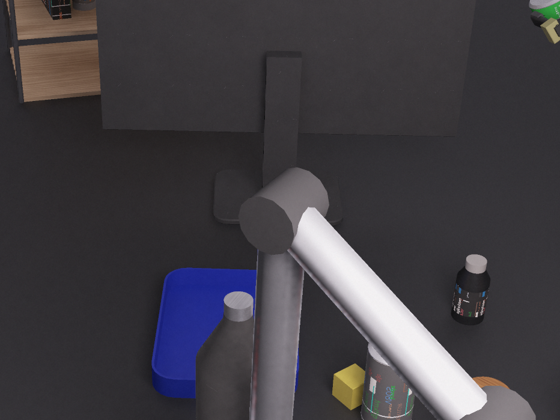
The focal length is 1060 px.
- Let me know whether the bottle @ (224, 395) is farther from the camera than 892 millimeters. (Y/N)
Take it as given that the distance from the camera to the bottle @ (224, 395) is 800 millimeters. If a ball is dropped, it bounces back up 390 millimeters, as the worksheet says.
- N
